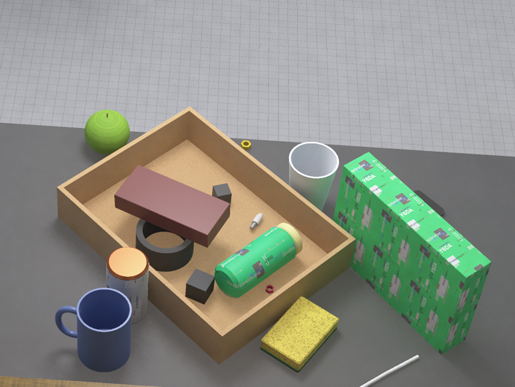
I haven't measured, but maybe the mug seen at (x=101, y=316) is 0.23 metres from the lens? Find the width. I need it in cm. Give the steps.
Depth ≈ 207.9 cm
Edges: (77, 345), (131, 314)
Size in the image = √((131 − 77)² + (345 − 314)²) = 62 px
Focal length ≈ 1350 px
True size = depth × size in the image ÷ focal length = 207.9 × 62 ÷ 1350 = 9.5 cm
